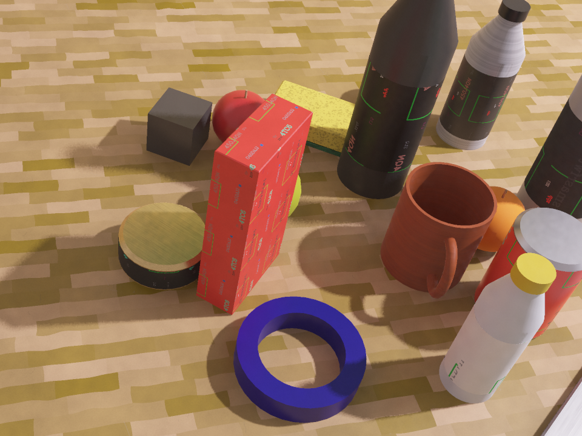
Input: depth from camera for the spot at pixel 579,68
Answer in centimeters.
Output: Roughly 107.9 cm.
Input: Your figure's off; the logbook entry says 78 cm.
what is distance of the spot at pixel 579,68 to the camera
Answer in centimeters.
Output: 78 cm.
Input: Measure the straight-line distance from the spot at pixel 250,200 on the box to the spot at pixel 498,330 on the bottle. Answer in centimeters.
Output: Roughly 15.6 cm.
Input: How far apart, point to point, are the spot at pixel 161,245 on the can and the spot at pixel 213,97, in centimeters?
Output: Roughly 19.8 cm.
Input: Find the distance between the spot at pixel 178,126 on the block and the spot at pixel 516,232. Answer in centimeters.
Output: Roughly 25.1 cm.
